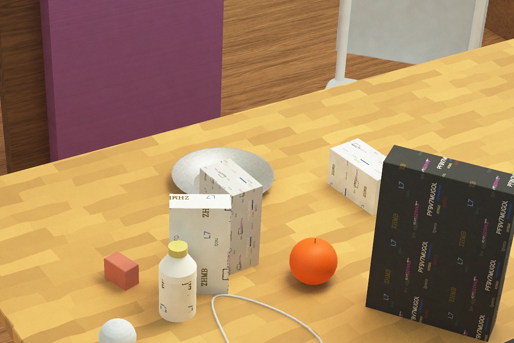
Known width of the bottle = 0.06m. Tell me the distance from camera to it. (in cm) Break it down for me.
True span ≈ 6.0 cm (from the question)
Endpoints: (159, 281), (196, 281)
Span in pixels = 196 − 159 = 37 px
Focal length ≈ 1160 px
Depth = focal length × true span ÷ span in pixels = 1160 × 6.0 ÷ 37 = 188.1 cm
